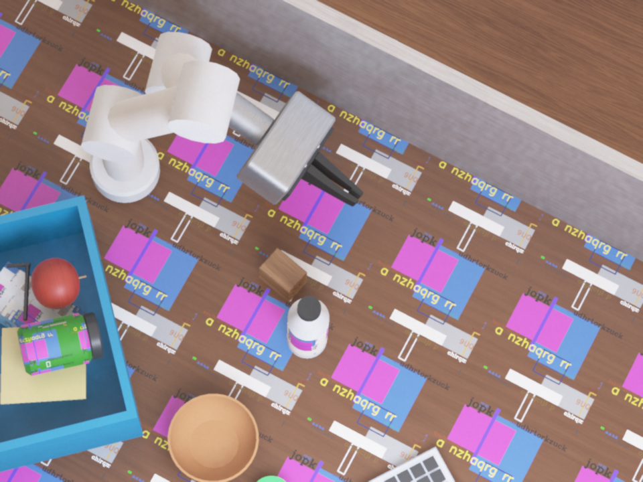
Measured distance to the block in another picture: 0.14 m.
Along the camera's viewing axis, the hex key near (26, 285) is 2.51 m out.
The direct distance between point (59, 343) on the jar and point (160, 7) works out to 0.53 m.
